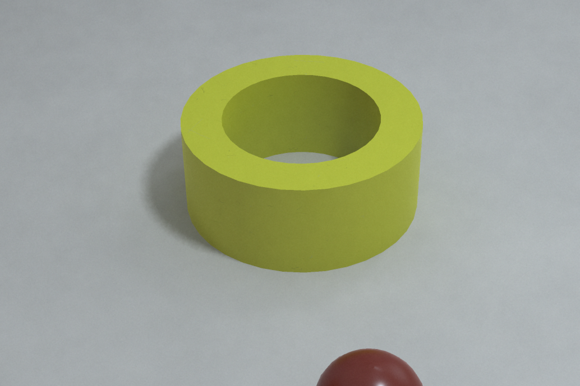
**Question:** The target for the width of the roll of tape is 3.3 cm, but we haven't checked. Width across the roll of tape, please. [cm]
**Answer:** 11

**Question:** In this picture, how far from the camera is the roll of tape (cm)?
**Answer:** 48.3

